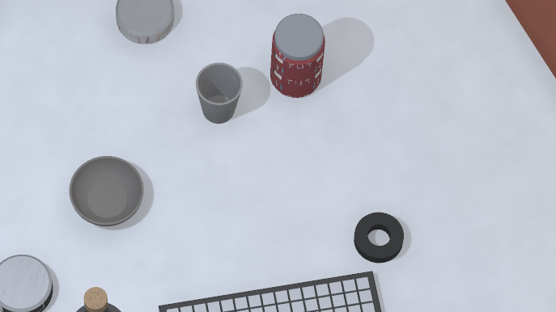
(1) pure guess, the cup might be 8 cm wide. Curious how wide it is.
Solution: 6 cm
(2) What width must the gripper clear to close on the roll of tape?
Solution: 7 cm
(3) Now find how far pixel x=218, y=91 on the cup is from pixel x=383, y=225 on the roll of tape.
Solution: 31 cm
